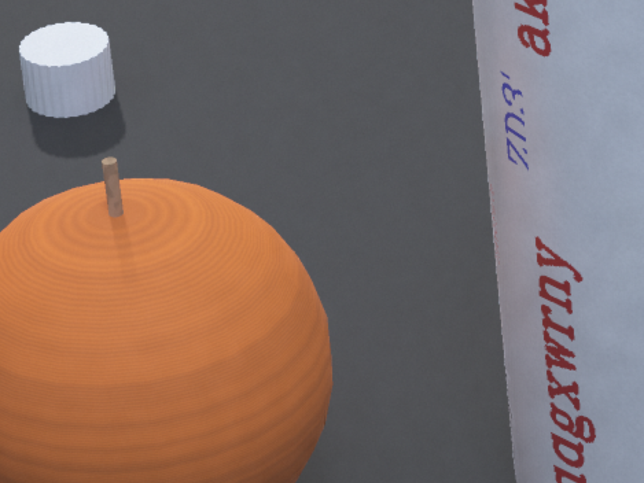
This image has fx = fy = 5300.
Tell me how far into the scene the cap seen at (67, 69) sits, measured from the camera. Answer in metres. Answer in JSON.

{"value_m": 1.033}

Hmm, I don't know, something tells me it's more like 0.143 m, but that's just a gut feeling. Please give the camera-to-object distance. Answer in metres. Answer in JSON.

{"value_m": 1.033}

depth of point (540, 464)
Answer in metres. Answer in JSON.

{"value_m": 0.886}

